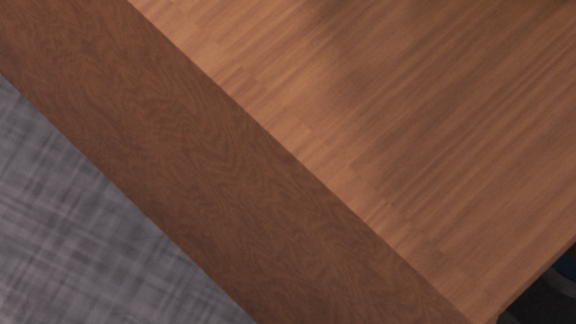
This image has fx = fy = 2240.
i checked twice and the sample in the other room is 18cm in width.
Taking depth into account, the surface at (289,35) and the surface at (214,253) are 14.5cm apart.
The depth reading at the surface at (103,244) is 85.4cm.
